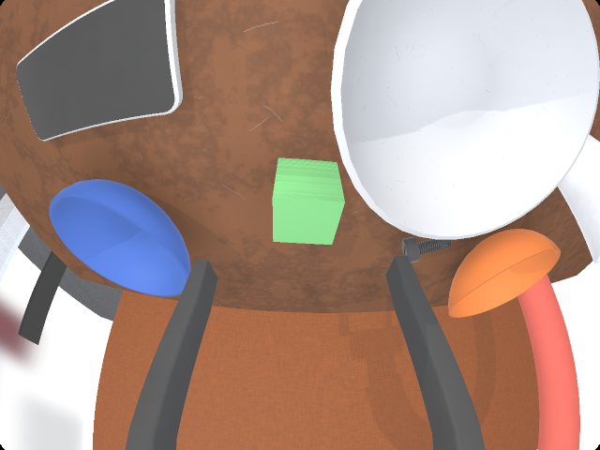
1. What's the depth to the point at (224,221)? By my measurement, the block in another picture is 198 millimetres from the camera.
The point at (224,221) sits about 184 millimetres away.
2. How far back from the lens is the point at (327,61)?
Roughly 93 millimetres.
